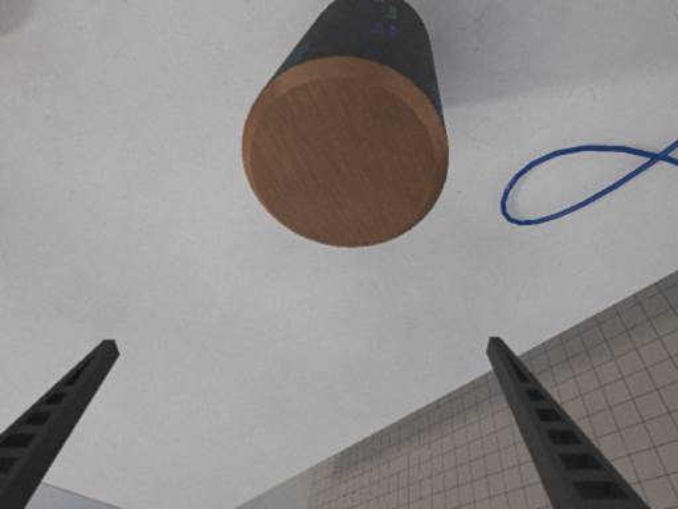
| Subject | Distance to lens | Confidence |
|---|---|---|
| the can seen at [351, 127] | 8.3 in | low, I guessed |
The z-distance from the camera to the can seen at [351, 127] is 4.7 in.
